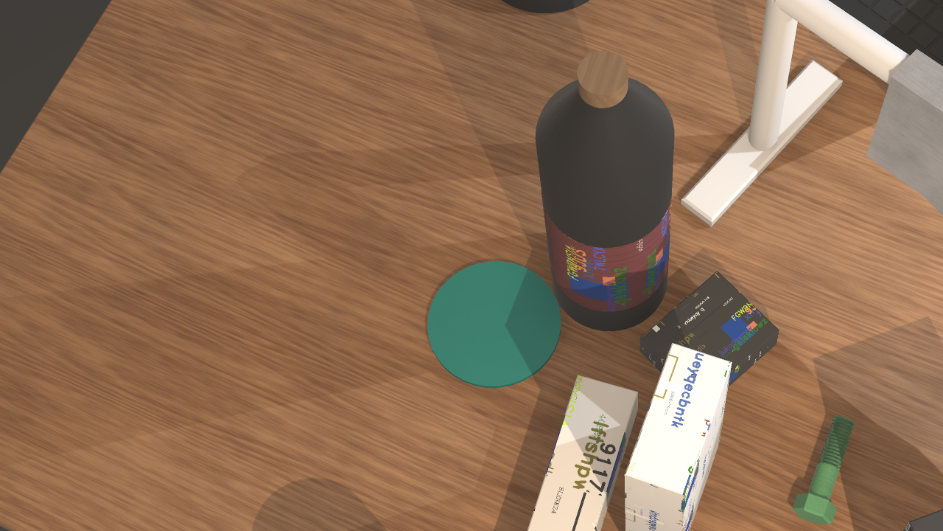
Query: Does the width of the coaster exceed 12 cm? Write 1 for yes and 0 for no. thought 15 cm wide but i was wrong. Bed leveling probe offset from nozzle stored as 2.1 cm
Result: 0
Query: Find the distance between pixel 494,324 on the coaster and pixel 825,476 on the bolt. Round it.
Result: Roughly 27 cm.
